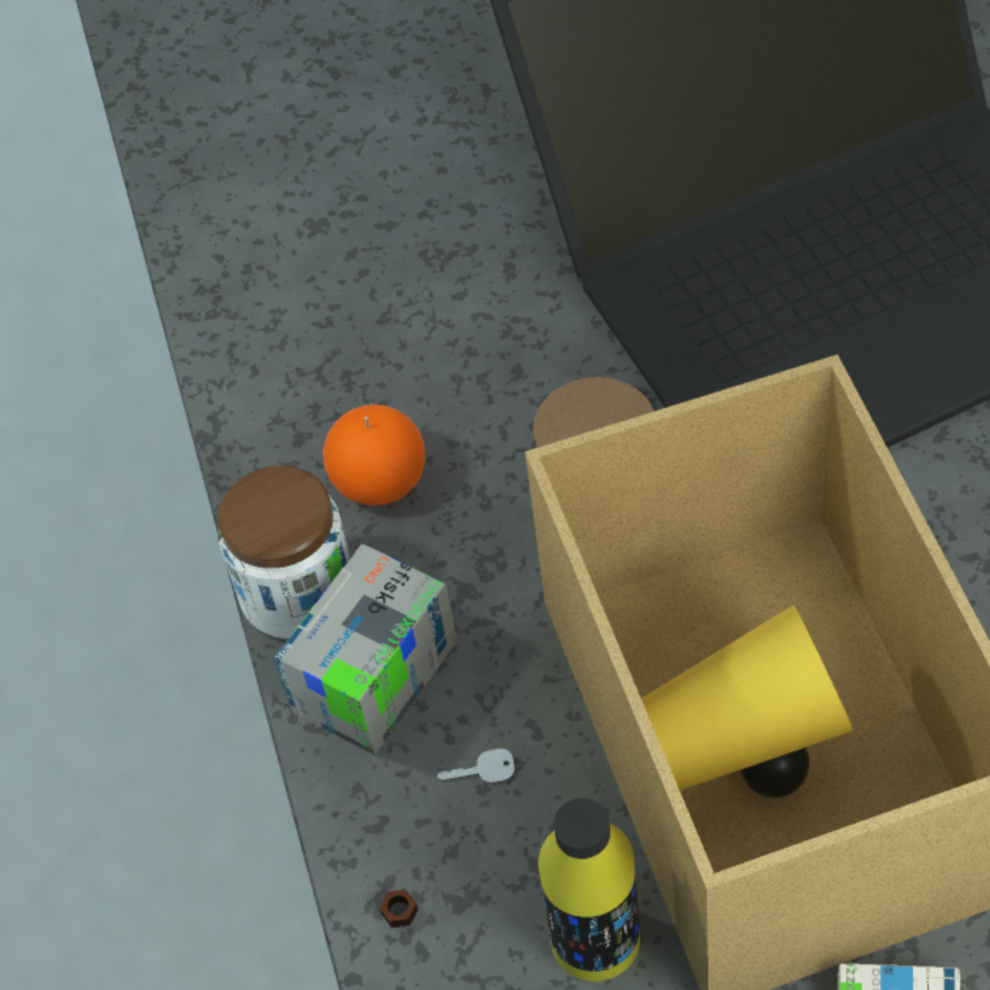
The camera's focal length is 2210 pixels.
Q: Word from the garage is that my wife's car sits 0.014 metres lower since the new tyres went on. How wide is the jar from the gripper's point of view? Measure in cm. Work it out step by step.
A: Distance ≈ 137.7 cm
Edge pixels: (227, 569), (342, 529)
Apparent size = √((342 − 227)² + (569 − 529)²) = 122 px
Actual size = distance × apparent size / focal length = 137.7 × 122 / 2210 = 7.6 cm
